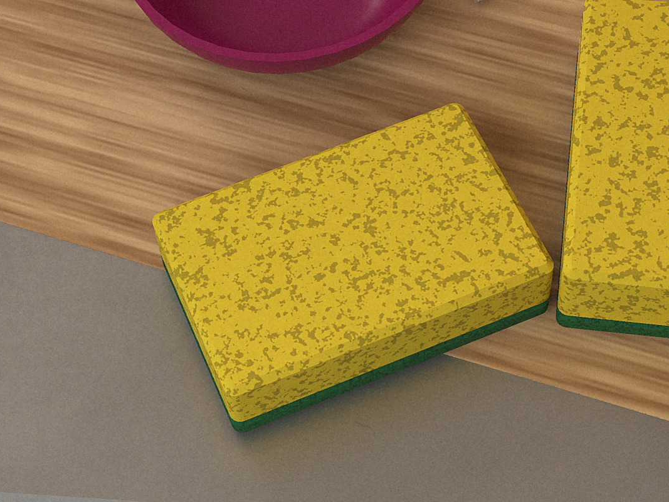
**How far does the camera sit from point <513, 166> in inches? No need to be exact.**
19 in, roughly.

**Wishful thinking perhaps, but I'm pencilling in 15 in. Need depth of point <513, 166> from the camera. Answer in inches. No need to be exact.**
It's 19 in away.

